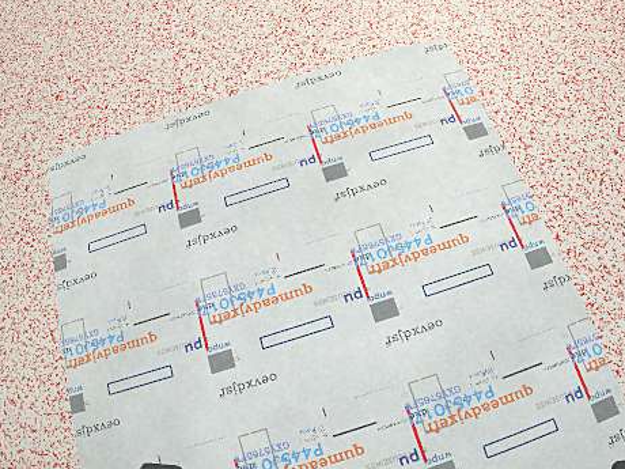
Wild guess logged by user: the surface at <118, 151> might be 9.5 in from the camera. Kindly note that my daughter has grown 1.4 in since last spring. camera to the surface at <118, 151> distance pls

Somewhere near 10.9 in.

